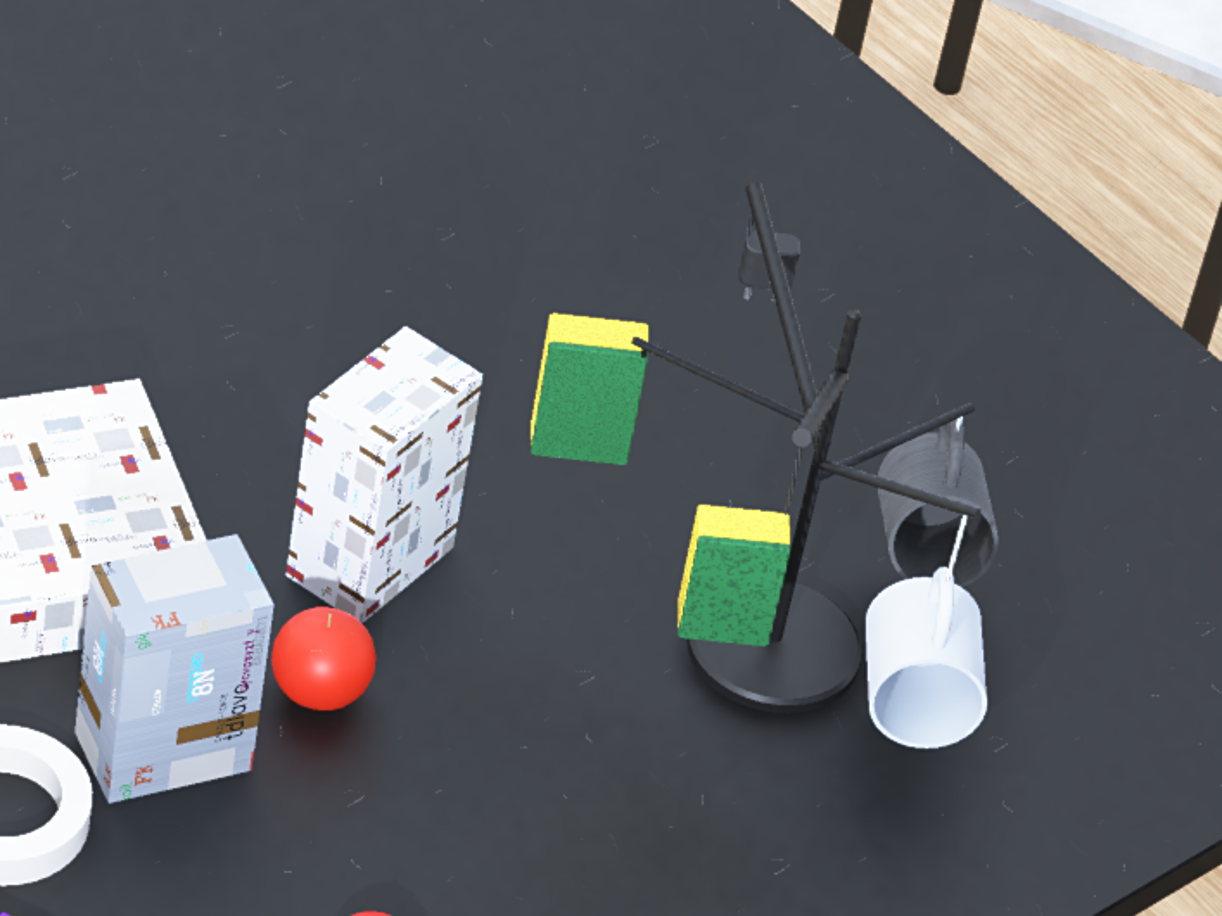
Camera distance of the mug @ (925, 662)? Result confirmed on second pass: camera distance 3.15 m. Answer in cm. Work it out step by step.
Distance from the camera = 315.0 cm (your figure)
No estimate is needed, so the answer is 315.0 cm.
